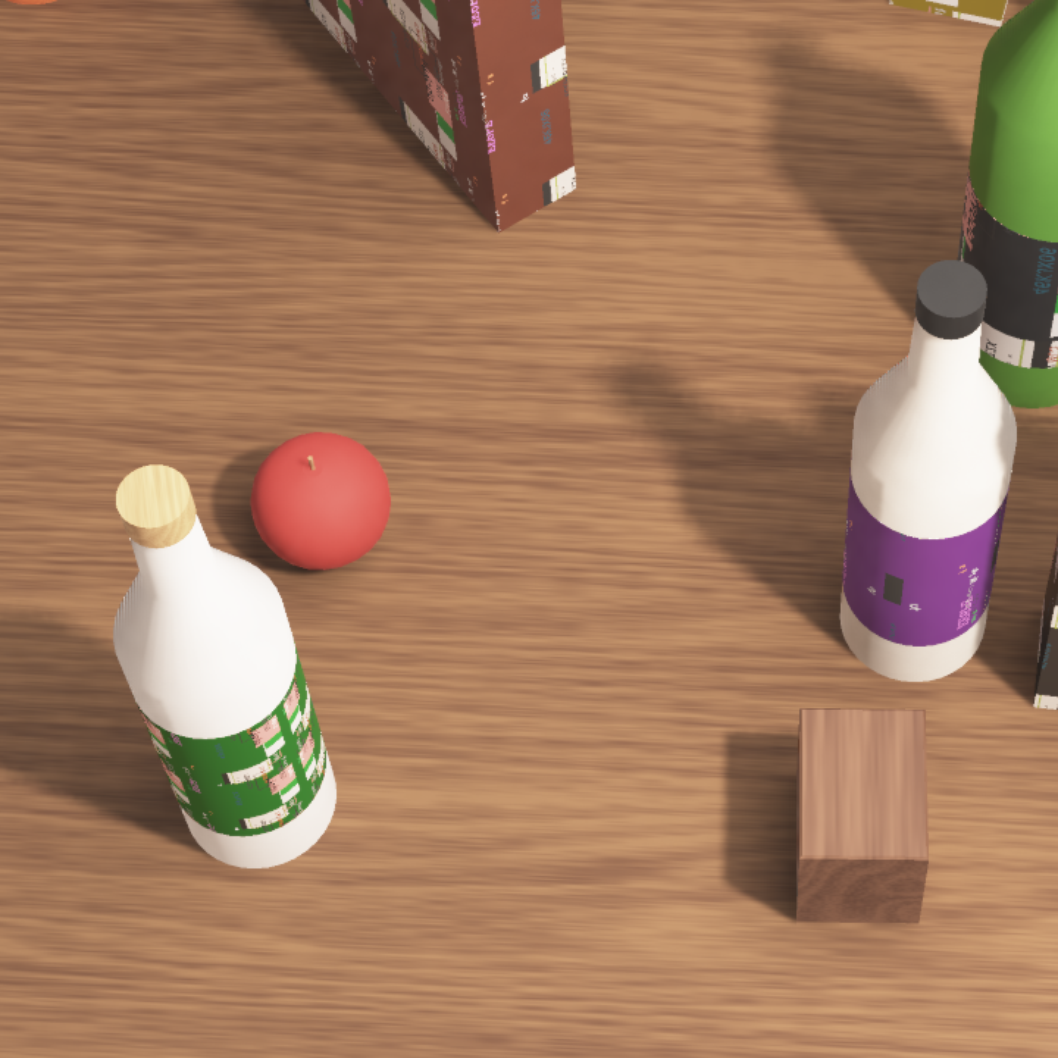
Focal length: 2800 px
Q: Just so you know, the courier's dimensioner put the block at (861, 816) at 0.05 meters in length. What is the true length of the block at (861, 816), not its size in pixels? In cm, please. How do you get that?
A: True size = 5.0 cm, as given
No estimate is needed, so the answer is 5.0 cm.
